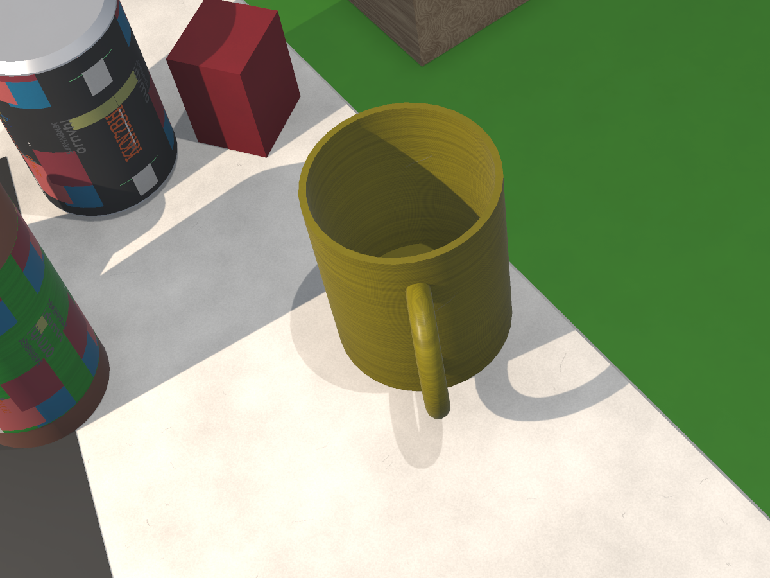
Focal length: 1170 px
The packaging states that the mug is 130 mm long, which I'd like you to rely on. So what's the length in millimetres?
130 millimeters
